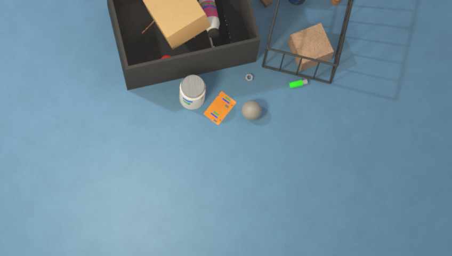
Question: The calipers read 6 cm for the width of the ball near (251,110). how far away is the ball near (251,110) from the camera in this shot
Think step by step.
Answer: Real size ≈ 6.0 cm (your figure)
Endpoints: (241, 110), (261, 110)
Size in pixels = 261 − 241 = 20 px
Focal length ≈ 1640 px
Distance from the camera = focal length × real size ÷ size in pixels = 1640 × 6.0 ÷ 20 = 492.0 cm
